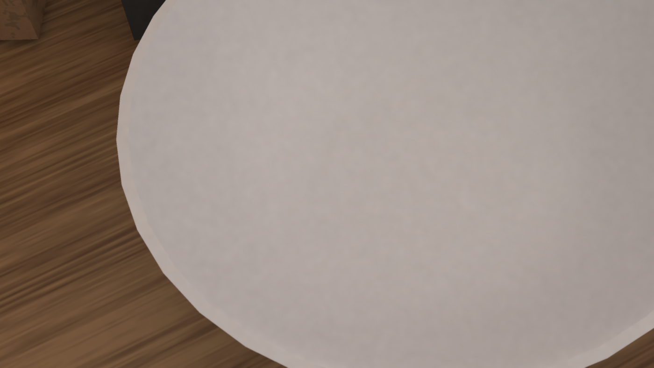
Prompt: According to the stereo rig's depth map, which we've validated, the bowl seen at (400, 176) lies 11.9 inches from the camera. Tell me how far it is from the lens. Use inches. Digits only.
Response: 11.9

